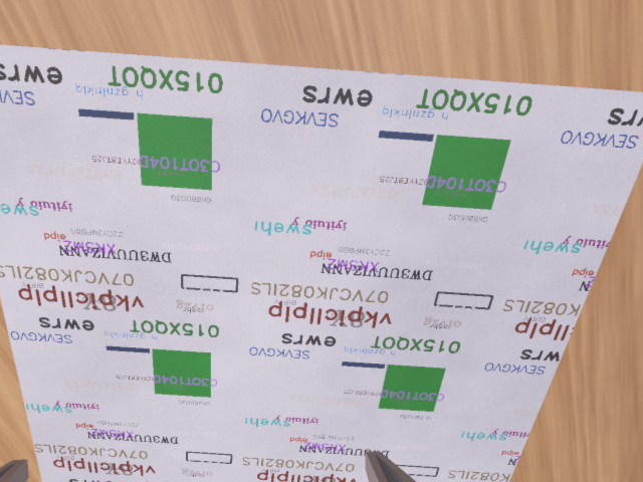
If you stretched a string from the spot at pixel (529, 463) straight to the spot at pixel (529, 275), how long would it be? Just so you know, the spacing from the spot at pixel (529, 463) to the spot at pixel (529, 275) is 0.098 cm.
That 0.098 cm doesn't fit this picture. I'd estimate 0.098 metres.
